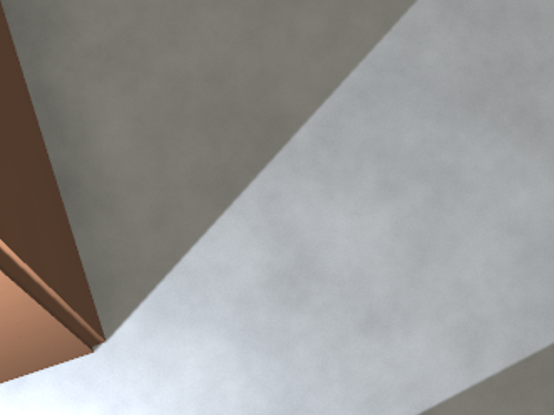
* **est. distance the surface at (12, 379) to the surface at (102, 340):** 56 mm.
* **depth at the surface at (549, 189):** 1080 mm.
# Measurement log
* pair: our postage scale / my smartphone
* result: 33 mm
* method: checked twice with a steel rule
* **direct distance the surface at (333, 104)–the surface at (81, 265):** 172 mm.
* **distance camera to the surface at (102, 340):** 1061 mm.
